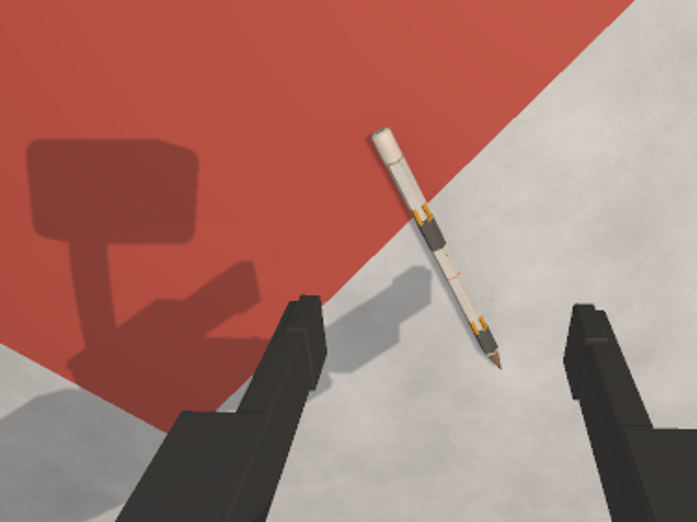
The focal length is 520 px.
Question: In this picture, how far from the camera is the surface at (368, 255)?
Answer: 25.2 cm.

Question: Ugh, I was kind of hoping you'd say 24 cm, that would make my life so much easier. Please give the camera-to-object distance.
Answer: 25.2 cm.

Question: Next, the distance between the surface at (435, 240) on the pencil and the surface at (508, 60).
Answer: 8.1 cm.

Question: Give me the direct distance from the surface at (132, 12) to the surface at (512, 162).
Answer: 15.9 cm.

